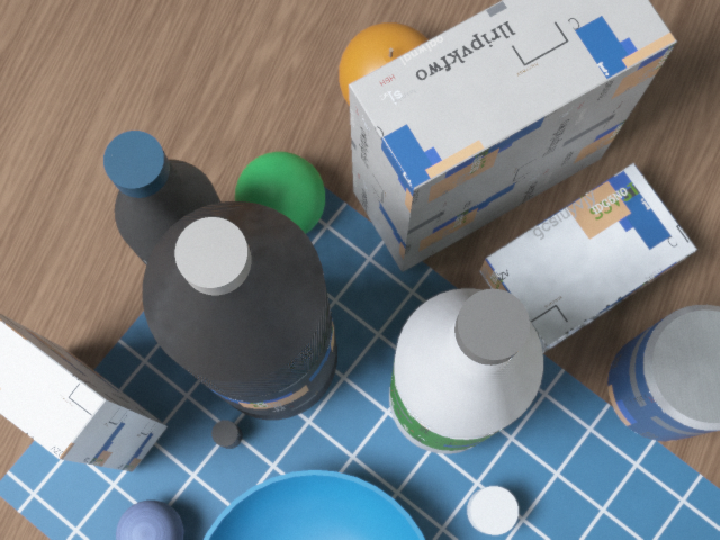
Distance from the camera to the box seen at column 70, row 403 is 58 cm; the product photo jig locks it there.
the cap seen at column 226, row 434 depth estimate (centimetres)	73
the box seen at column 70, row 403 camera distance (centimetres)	58
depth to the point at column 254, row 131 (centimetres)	80
